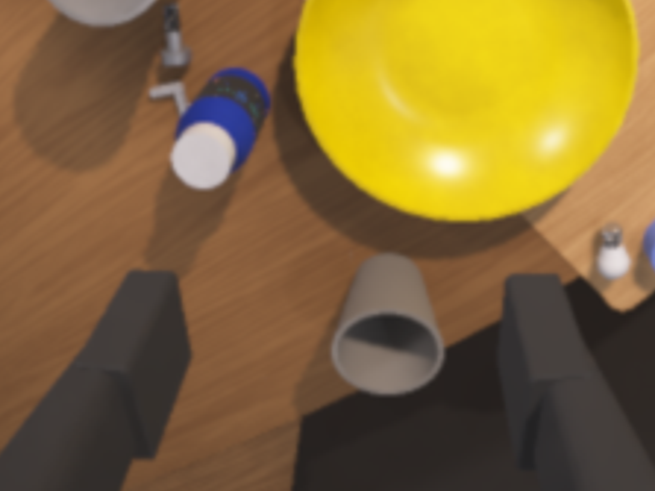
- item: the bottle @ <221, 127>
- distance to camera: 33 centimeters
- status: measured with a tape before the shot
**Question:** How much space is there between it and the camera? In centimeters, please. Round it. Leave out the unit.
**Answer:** 33

